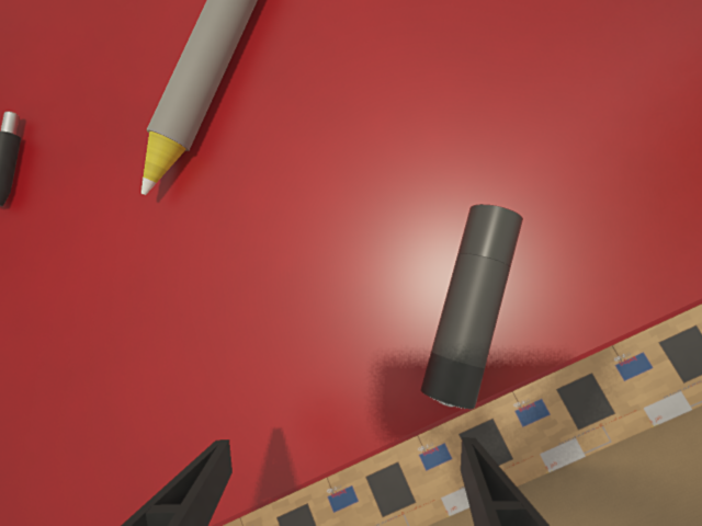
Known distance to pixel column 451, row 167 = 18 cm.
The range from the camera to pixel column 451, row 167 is 18 cm.
